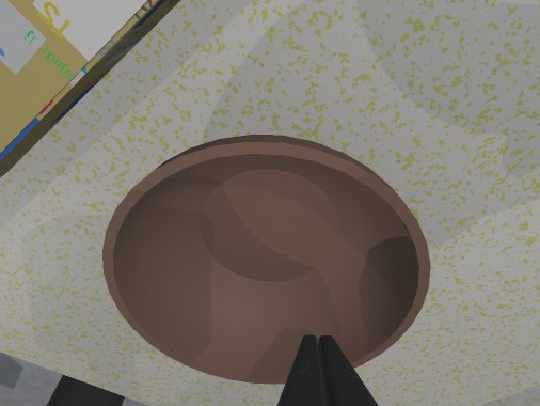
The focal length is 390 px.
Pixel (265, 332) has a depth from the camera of 5.8 inches.
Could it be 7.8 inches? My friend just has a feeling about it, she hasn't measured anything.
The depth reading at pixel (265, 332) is 5.8 inches.
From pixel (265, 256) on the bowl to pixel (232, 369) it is 1.6 inches.
